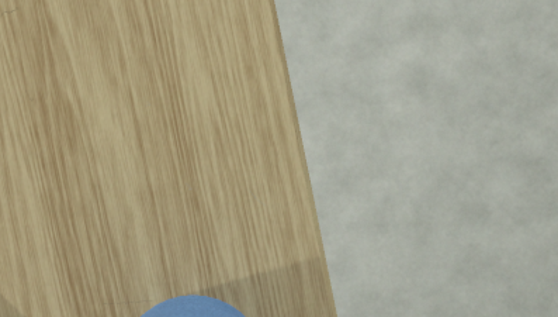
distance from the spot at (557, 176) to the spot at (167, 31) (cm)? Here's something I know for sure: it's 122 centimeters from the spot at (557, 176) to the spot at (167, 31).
I'll go with the given 122 cm.

